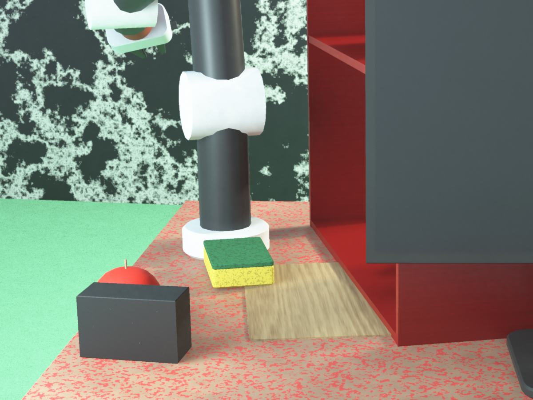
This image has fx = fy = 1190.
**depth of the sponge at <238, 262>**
141.4 cm

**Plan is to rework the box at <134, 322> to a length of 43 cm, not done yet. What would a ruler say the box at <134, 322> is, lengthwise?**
11.4 cm

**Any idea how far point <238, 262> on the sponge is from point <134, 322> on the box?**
25.1 cm

